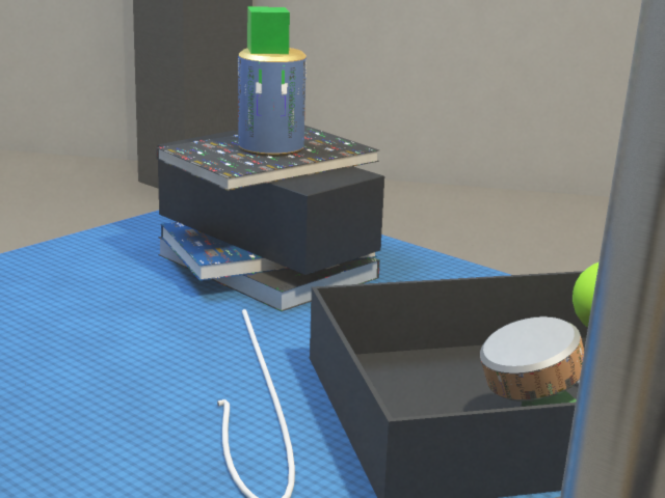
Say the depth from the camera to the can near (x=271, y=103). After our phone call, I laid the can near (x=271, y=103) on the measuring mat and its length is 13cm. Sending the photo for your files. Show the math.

Actual span ≈ 13.0 cm (your figure)
Opposite edges: (271, 156), (272, 54)
Apparent span = sqrt((272 - 271)^2 + (156 - 54)^2) = 102 px
Focal length ≈ 1080 px
Distance = focal length * actual span / apparent span = 1080 * 13.0 / 102 = 137.6 cm
